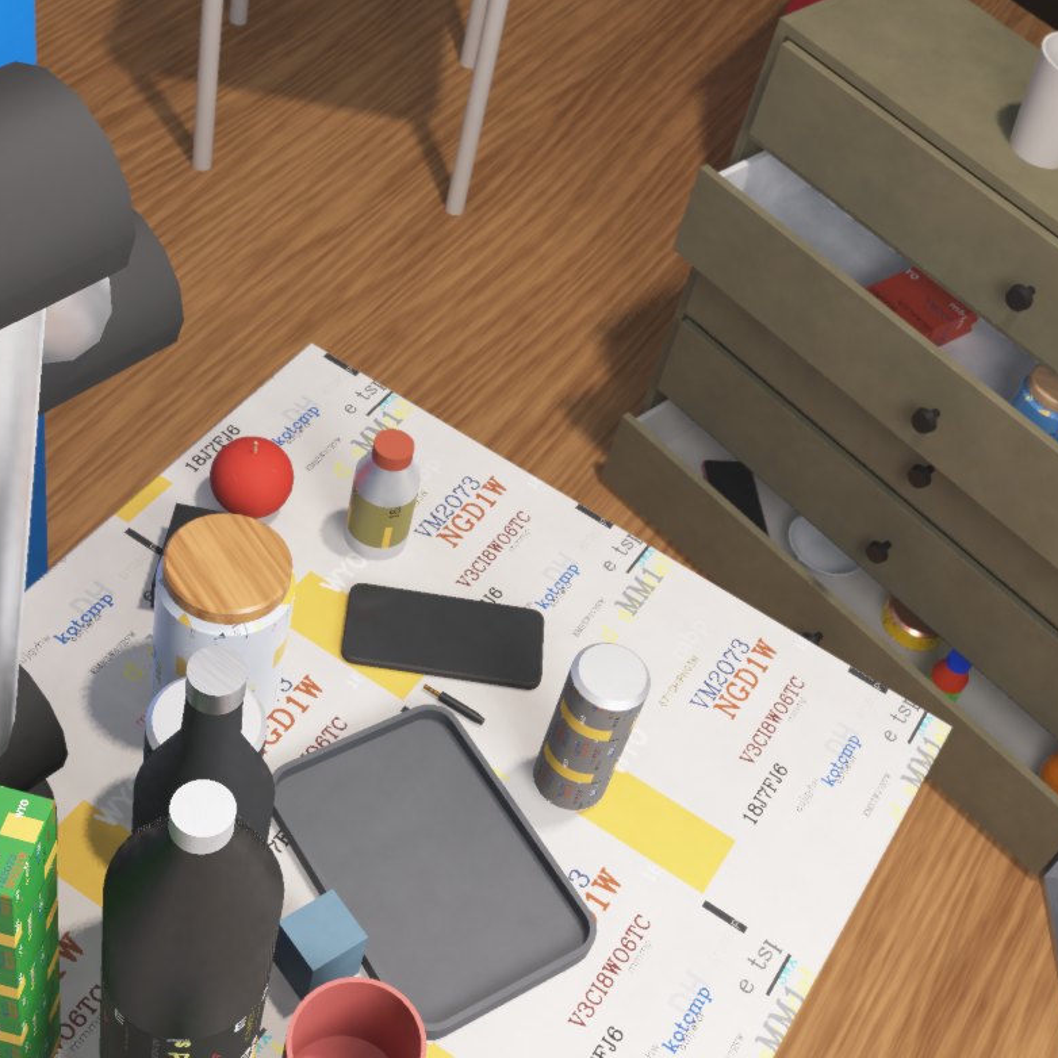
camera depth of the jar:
106.6 centimetres
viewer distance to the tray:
113.5 centimetres
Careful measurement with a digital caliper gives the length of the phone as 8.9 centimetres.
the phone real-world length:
8.9 centimetres
